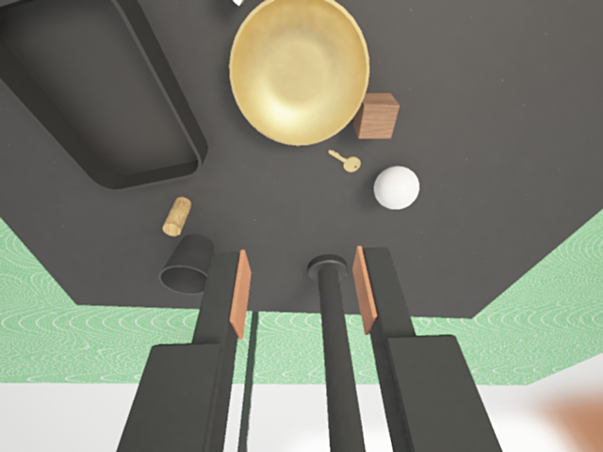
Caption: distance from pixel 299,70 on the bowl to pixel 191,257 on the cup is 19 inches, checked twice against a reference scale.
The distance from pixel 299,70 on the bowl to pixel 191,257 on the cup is 19 inches.
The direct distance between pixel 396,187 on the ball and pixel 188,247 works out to 20 inches.
